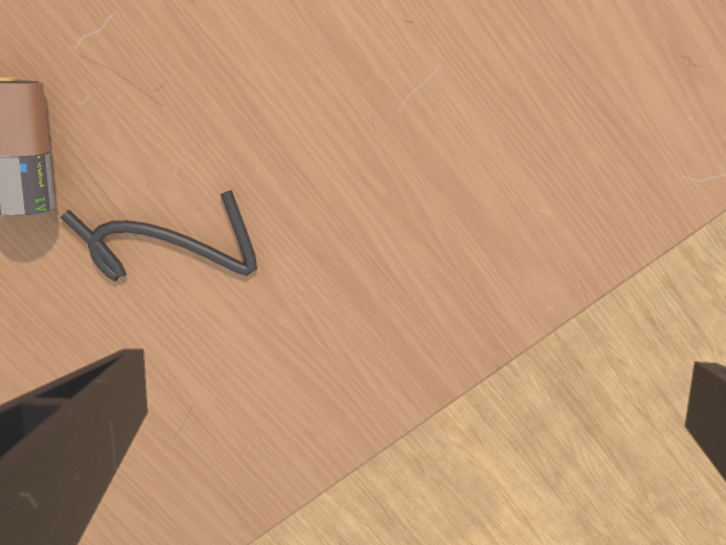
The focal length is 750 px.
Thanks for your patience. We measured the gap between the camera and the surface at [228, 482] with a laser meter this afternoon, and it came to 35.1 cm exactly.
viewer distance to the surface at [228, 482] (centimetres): 35.1
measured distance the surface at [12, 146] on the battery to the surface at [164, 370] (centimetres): 11.5
